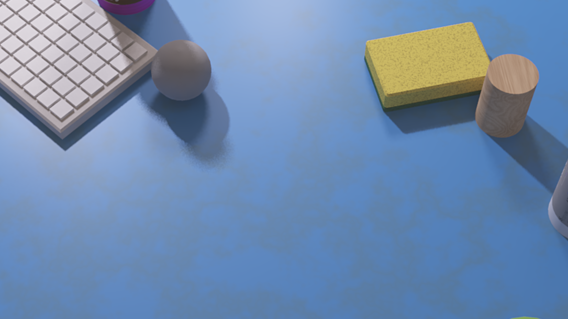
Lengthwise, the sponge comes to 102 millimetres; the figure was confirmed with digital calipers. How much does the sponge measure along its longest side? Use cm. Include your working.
Real size = 10.2 cm (your figure)
Answer: 10.2 cm
